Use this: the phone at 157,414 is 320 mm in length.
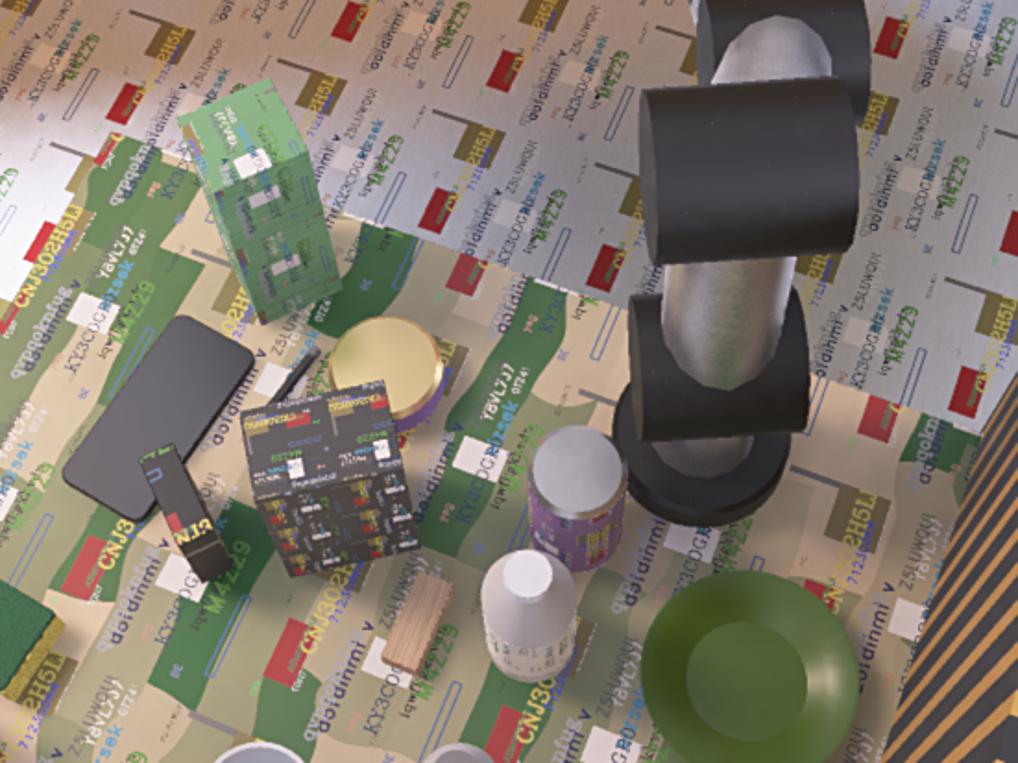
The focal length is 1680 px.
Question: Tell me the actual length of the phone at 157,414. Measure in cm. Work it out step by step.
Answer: Actual span = 32.0 cm, as given
So the length is 32.0 cm.
